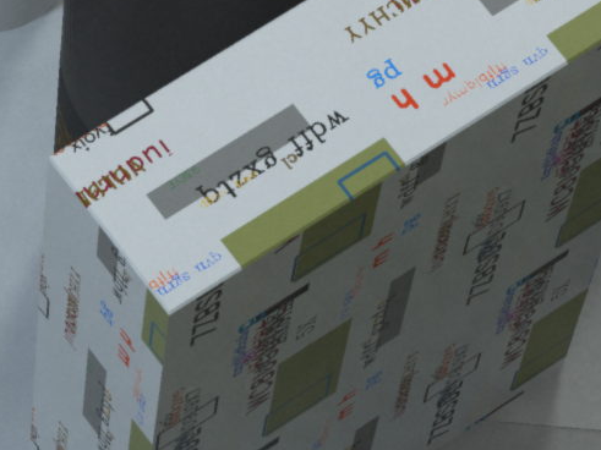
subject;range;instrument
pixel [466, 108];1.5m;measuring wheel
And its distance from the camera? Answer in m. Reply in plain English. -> 1.5m from the camera.
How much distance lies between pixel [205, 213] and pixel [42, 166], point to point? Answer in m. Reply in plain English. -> I get 0.38m.
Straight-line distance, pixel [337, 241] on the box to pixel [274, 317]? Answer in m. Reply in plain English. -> 0.04m
